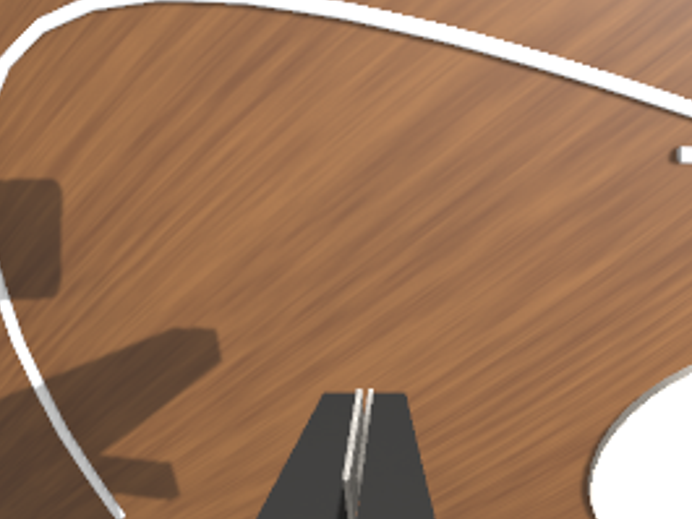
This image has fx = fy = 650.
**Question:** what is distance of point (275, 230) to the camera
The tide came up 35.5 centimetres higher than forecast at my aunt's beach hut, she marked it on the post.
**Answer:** around 17.5 centimetres

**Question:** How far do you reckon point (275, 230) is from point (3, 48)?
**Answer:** around 9.5 centimetres

